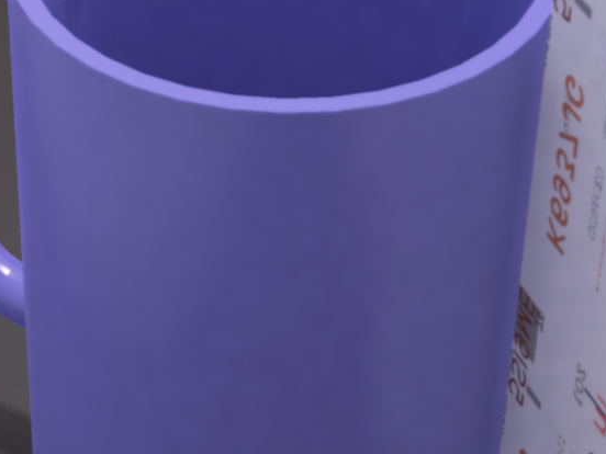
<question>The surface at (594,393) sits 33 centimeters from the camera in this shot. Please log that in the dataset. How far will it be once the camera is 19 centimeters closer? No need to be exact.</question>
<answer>14 centimeters</answer>
